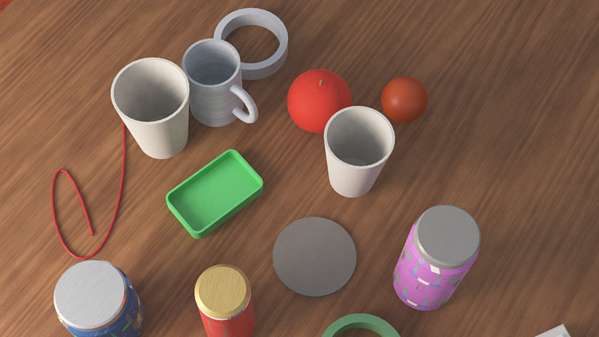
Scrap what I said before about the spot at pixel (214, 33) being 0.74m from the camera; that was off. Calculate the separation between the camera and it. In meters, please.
The z-distance from the camera to the spot at pixel (214, 33) is 1.005m.
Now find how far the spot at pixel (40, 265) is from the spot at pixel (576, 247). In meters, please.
Measured point to point, the spot at pixel (576, 247) and the spot at pixel (40, 265) are 0.613m apart.
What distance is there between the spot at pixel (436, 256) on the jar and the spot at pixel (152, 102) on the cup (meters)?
Going straight from the spot at pixel (436, 256) on the jar to the spot at pixel (152, 102) on the cup covers 0.4m.
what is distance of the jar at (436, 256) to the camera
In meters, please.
The camera sees the jar at (436, 256) at a depth of 0.746m.
